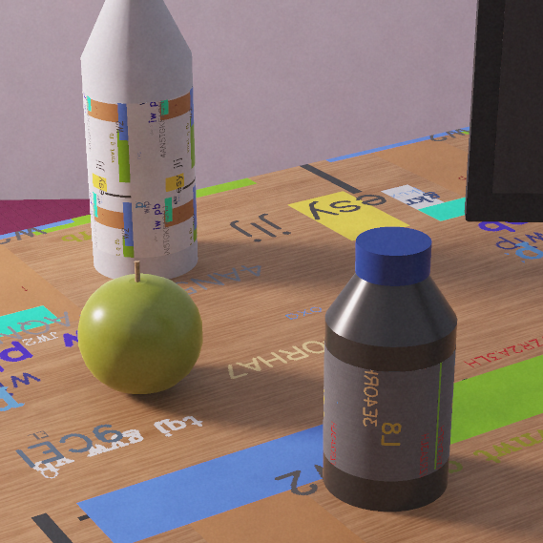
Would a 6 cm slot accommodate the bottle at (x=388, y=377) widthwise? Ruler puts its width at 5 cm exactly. yes
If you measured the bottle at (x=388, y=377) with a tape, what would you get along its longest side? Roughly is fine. 11 cm
